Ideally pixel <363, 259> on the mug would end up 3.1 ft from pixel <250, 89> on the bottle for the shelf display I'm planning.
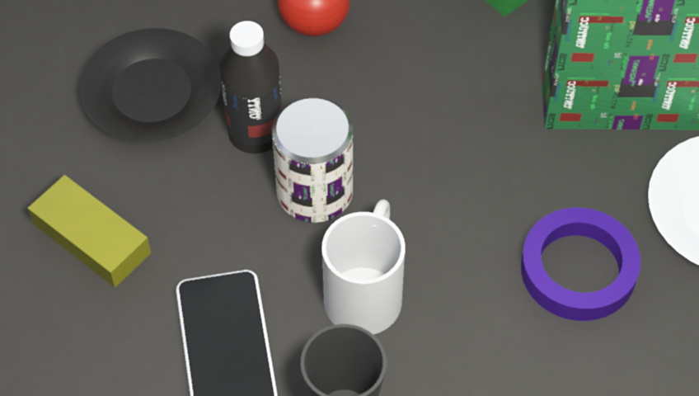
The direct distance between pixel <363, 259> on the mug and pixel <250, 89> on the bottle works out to 0.6 ft.
